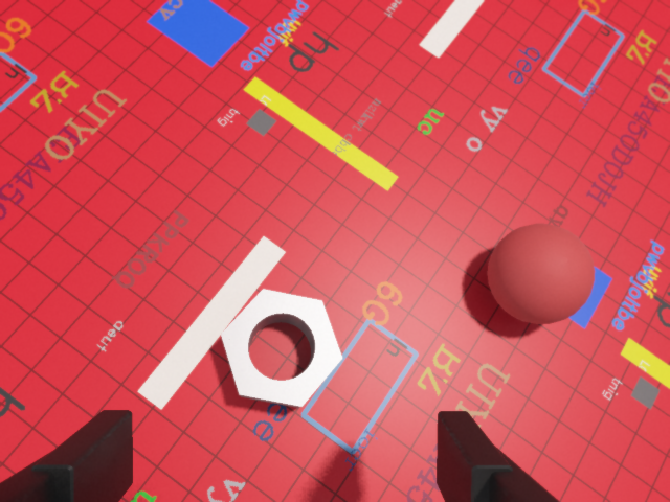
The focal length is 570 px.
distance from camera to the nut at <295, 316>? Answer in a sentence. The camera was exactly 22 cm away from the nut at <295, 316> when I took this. The answer is 22 cm.
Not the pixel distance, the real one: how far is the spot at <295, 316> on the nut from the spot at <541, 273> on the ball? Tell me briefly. Straight line: 9.6 cm.
